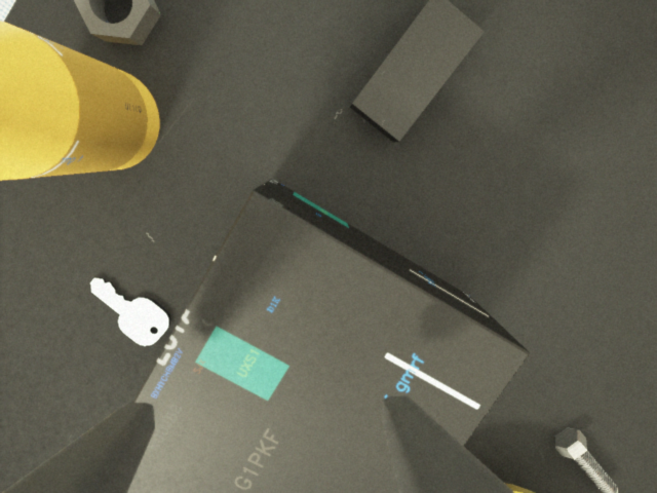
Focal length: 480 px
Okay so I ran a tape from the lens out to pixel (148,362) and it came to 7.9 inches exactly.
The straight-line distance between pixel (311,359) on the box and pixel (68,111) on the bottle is 3.6 inches.
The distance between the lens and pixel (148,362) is 7.9 inches.
